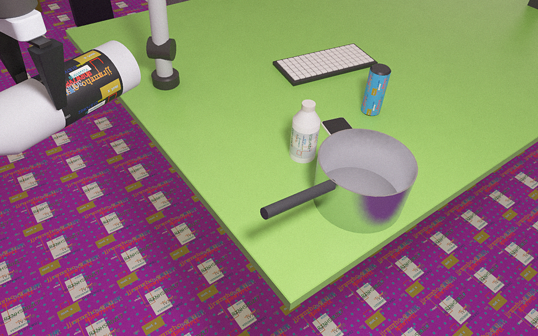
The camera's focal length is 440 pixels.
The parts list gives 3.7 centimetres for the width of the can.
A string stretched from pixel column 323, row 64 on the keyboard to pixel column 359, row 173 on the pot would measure 33.1 centimetres.
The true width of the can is 3.7 centimetres.
